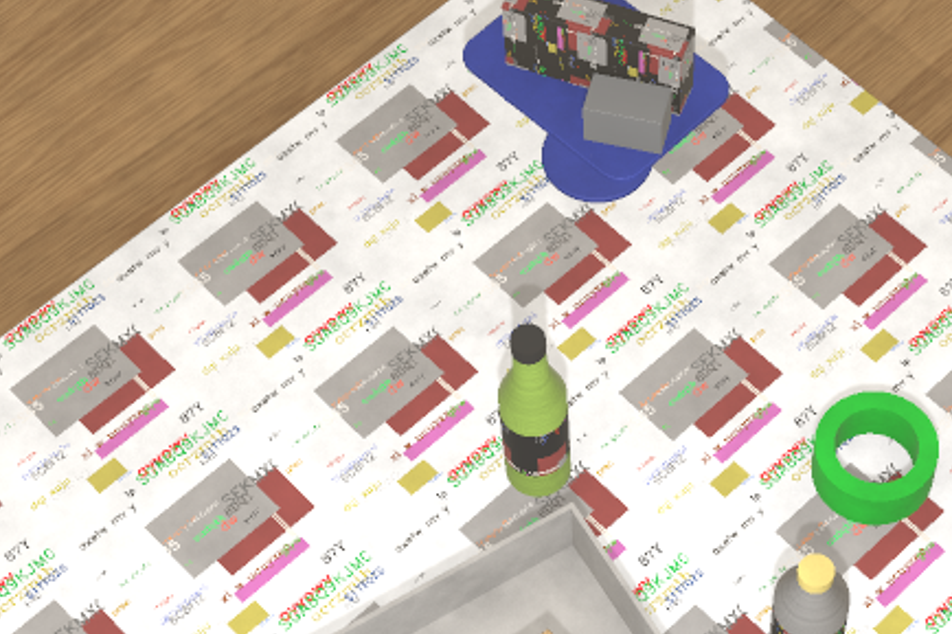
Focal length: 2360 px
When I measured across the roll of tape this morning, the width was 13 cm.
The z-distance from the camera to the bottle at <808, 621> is 226 cm.
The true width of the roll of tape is 13 cm.
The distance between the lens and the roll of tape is 251 cm.
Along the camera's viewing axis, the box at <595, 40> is 248 cm out.
